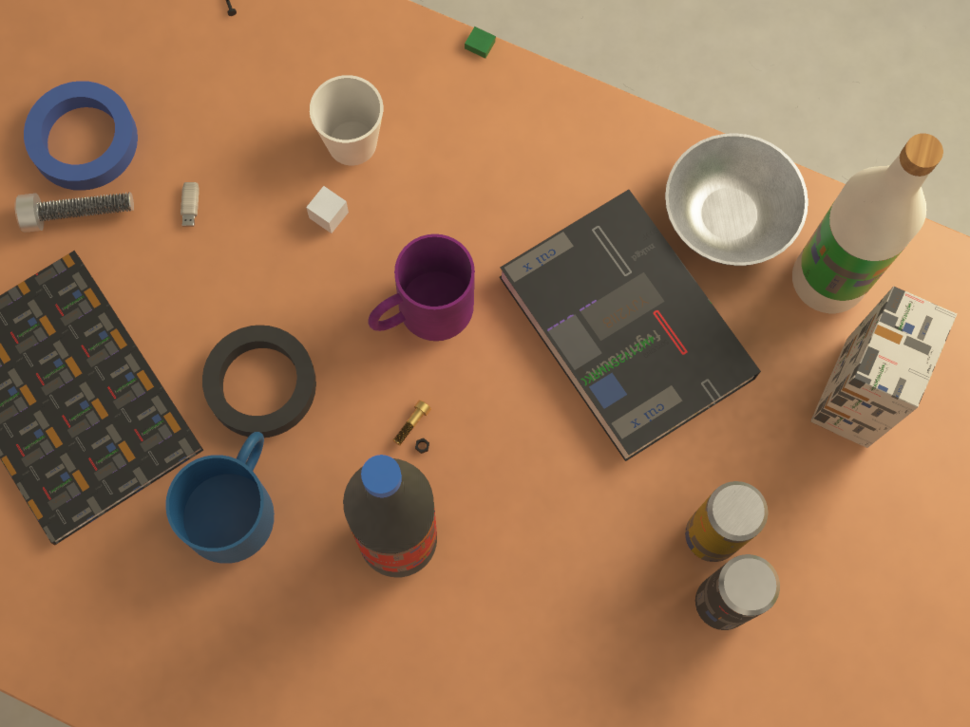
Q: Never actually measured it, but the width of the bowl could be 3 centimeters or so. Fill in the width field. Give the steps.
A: Distance ~ 141.6 cm
Endpoints: (672, 167), (800, 231)
Size in pixels = sqrt((800 - 672)**2 + (231 - 167)**2) = 143 px
Focal length ~ 1420 px
Actual size = distance * size in pixels / focal length = 141.6 * 143 / 1420 = 14.3 cm
